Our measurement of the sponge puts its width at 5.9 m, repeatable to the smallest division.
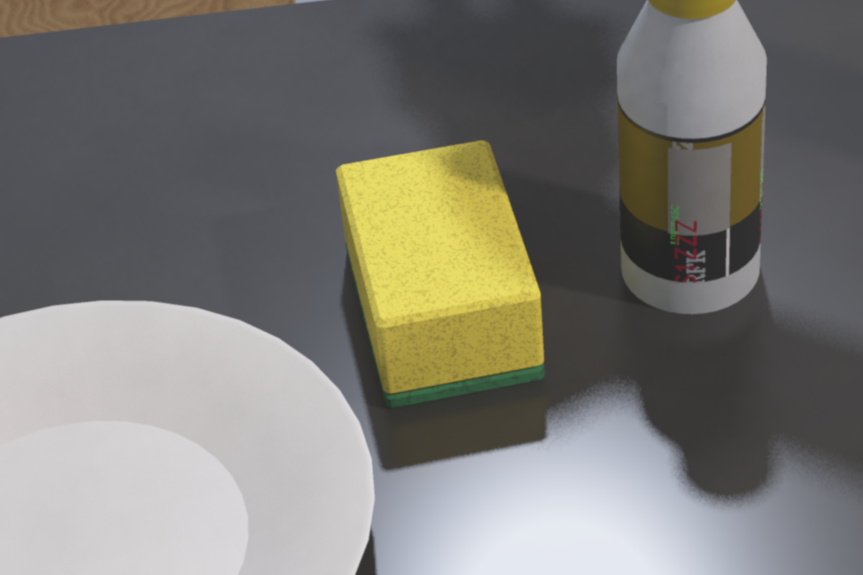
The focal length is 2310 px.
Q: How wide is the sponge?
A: 5.9 m can't be right. It looks like about 5.9 centimetres.
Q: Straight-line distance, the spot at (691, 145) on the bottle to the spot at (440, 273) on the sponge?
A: 9.4 centimetres.
